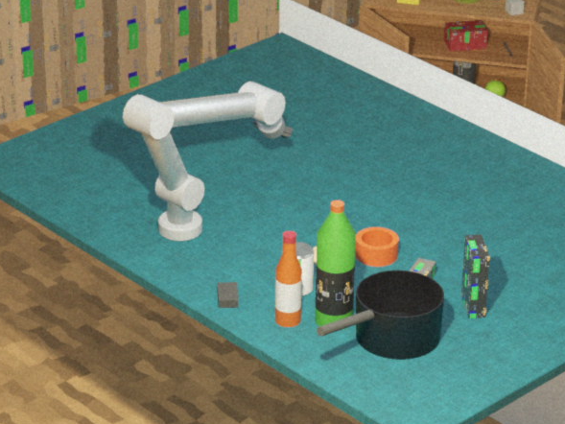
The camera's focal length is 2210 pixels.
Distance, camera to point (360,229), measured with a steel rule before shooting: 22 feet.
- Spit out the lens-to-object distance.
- 22 feet
